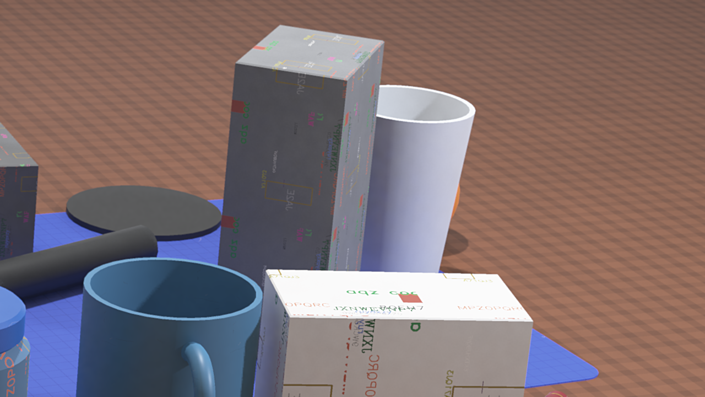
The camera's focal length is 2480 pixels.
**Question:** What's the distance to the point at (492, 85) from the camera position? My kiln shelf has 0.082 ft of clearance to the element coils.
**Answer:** Measured from the camera, the point at (492, 85) is 6.4 ft away.

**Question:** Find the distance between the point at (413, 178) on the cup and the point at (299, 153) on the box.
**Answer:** The straight-line distance between the point at (413, 178) on the cup and the point at (299, 153) on the box is 0.4 ft.

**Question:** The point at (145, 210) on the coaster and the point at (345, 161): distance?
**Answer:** Going straight from the point at (145, 210) on the coaster to the point at (345, 161) covers 0.9 ft.

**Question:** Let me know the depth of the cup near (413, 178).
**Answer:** The cup near (413, 178) is at a depth of 4.6 ft.

